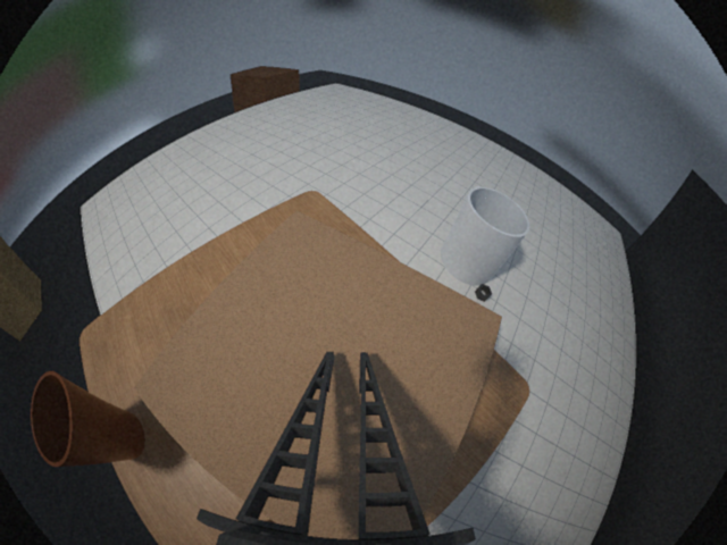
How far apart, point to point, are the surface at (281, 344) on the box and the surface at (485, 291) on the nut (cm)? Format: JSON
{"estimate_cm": 25.5}
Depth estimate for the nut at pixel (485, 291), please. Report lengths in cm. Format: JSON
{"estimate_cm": 30.5}
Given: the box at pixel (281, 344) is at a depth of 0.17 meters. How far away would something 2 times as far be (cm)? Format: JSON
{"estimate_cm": 34}
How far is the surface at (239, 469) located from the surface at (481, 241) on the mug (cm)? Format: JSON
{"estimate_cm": 29.5}
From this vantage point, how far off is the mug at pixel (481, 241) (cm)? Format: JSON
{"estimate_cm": 25.6}
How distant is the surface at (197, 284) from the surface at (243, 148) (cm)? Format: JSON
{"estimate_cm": 33.6}
